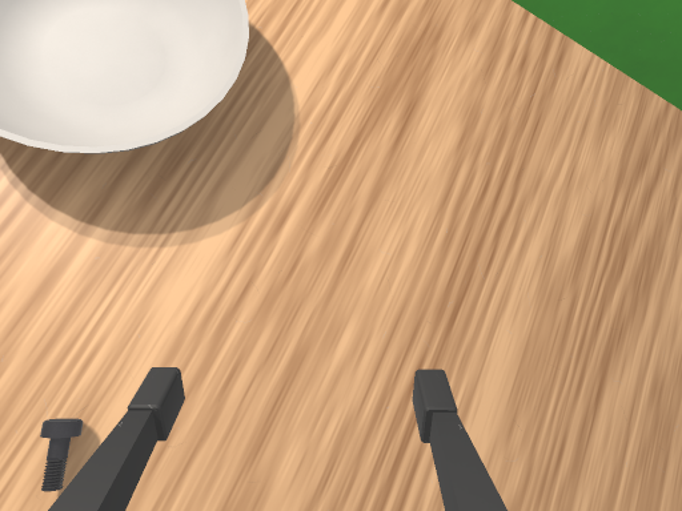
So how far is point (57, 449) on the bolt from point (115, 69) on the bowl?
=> 18.9 cm
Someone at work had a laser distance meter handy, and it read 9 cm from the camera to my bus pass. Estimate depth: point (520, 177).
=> 29.5 cm
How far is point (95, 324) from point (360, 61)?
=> 21.6 cm
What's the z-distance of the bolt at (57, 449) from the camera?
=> 18.8 cm
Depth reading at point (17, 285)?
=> 20.8 cm
